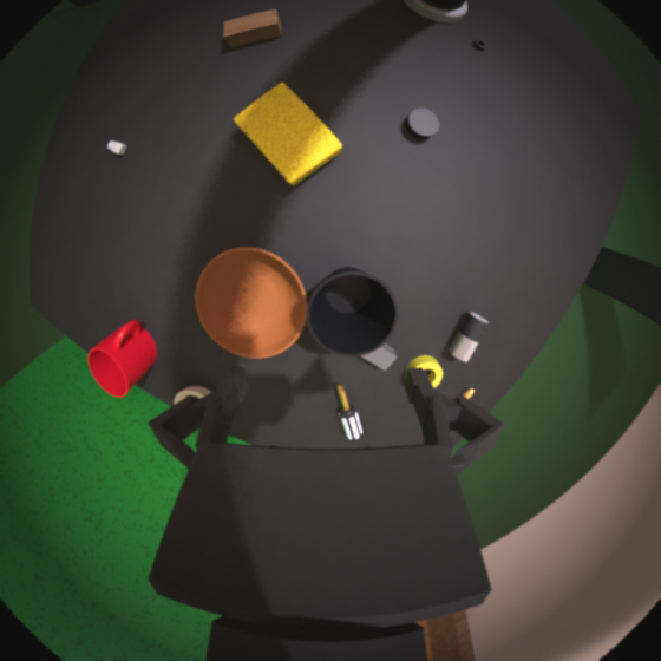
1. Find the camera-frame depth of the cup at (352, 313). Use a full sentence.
The camera sees the cup at (352, 313) at a depth of 12.9 inches.
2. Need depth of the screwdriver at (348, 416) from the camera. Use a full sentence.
The screwdriver at (348, 416) sits 14.8 inches from the camera.
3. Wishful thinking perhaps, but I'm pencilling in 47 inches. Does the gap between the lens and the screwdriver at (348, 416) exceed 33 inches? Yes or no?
No
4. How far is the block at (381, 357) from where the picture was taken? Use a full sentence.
Measured from the camera, the block at (381, 357) is 13.2 inches away.
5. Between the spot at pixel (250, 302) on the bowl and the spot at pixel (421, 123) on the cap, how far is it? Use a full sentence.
As the crow flies, the spot at pixel (421, 123) on the cap to the spot at pixel (250, 302) on the bowl is 11.8 inches.
